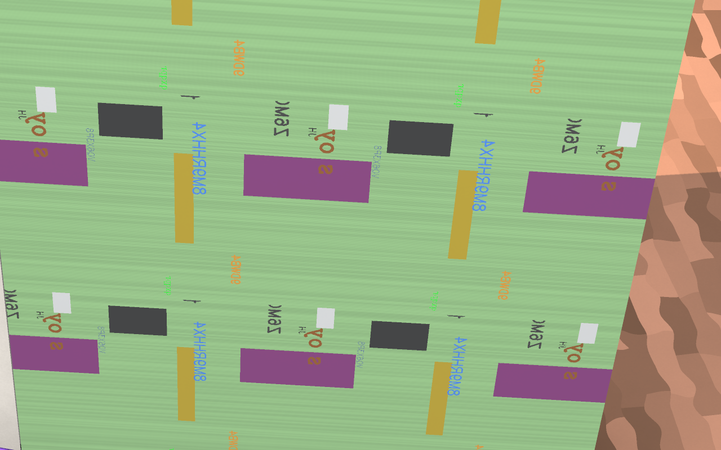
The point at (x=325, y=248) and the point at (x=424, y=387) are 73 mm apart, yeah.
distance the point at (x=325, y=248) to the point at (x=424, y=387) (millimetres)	73
